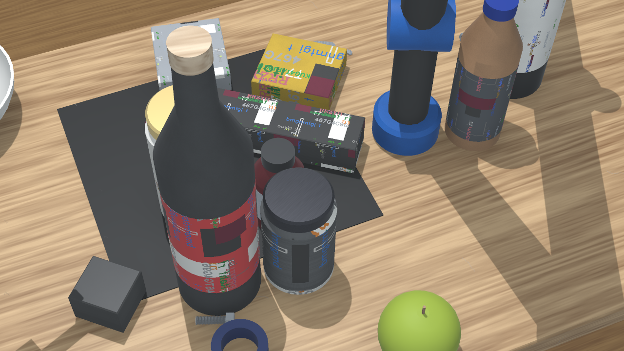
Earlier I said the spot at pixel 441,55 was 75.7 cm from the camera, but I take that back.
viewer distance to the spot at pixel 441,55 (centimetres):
103.5
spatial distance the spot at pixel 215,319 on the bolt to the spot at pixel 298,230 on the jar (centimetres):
12.5
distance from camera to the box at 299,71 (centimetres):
98
